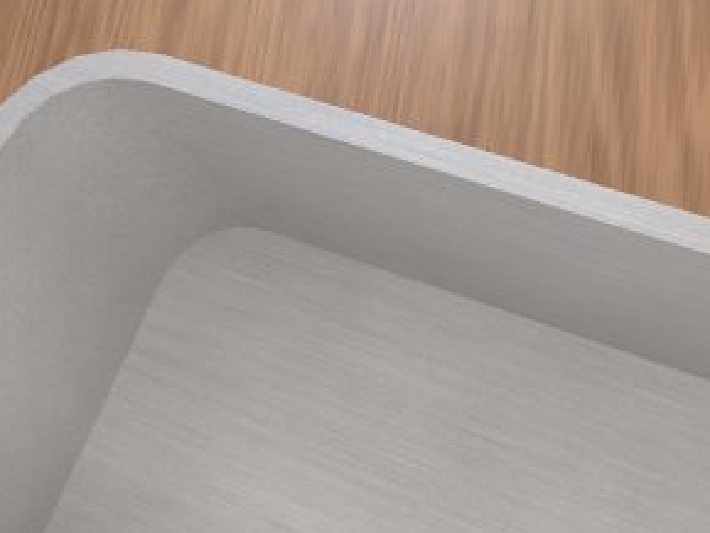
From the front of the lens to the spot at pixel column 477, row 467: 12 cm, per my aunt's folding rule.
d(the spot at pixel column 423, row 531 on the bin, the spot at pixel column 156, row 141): 6 cm
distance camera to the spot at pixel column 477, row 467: 12 cm
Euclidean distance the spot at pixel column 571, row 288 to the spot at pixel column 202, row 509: 6 cm
